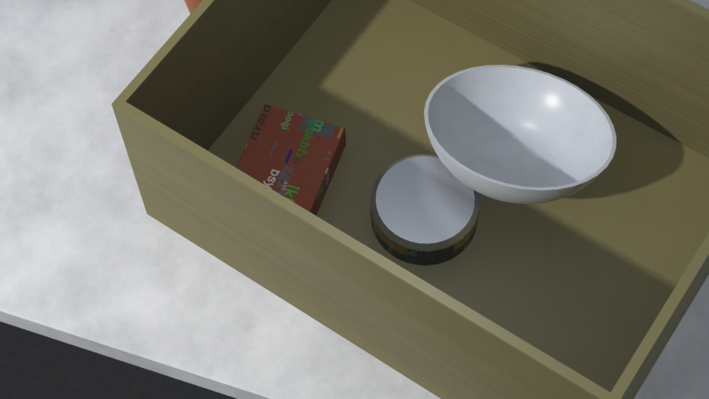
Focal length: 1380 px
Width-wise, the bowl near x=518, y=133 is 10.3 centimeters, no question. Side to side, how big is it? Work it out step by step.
Real size = 10.3 cm (your figure)
So the width is 10.3 cm.
